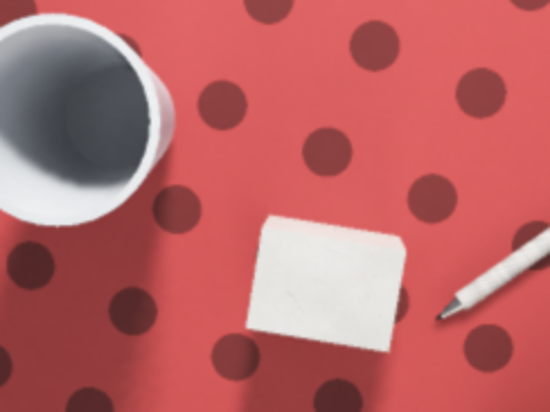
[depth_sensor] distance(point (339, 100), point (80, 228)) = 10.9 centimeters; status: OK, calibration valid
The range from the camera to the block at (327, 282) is 35.6 centimeters.
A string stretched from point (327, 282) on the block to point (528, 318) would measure 8.7 centimeters.
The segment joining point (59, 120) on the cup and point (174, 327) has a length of 8.9 centimeters.
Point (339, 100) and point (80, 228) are 10.9 centimeters apart.
